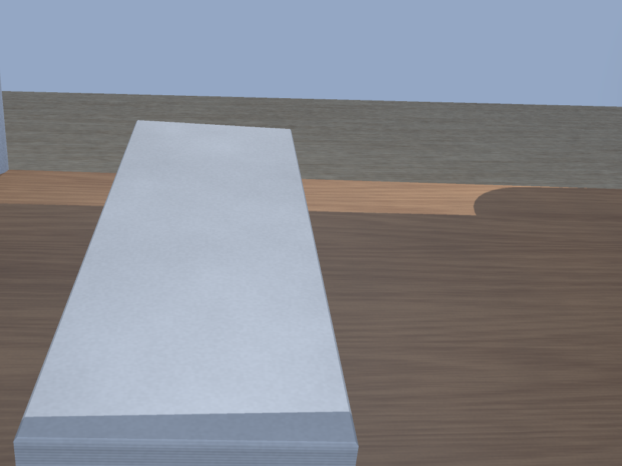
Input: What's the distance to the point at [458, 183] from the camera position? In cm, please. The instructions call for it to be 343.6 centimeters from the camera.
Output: 375.4
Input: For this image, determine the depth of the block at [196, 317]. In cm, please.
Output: 12.6
